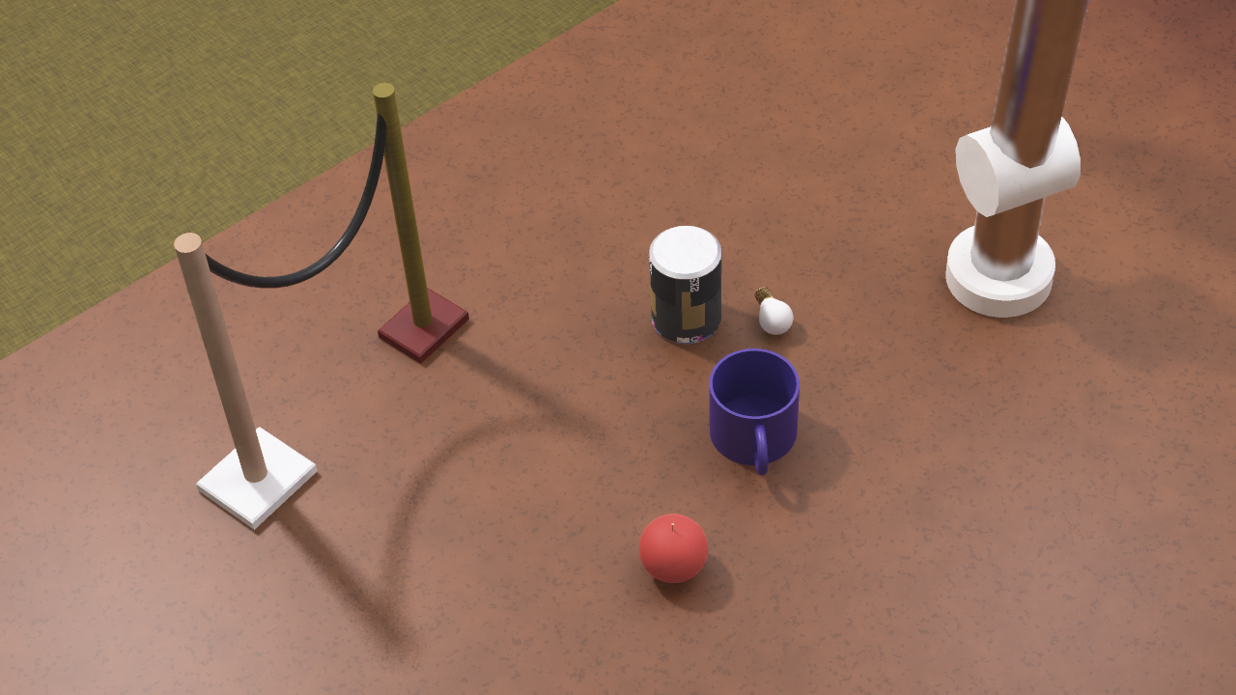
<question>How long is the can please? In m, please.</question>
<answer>0.12 meters</answer>
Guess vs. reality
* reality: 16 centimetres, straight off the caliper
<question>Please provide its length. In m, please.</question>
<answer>0.16 meters</answer>
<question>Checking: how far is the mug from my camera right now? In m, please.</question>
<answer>2.65 meters</answer>
